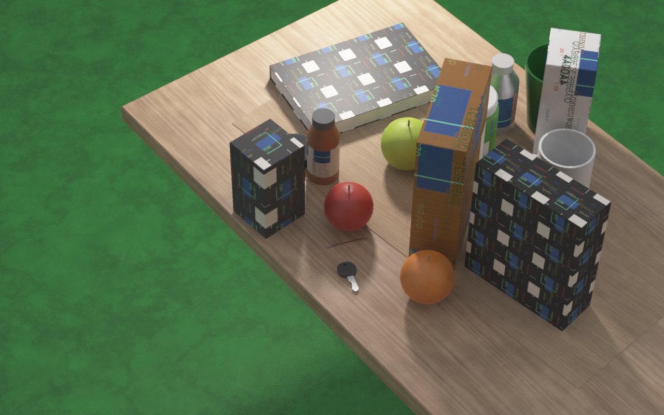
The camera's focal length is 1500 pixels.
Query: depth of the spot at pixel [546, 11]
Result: 330 cm
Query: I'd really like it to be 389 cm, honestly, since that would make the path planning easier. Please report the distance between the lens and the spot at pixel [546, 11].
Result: 330 cm
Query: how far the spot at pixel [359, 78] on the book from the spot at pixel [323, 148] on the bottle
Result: 20 cm
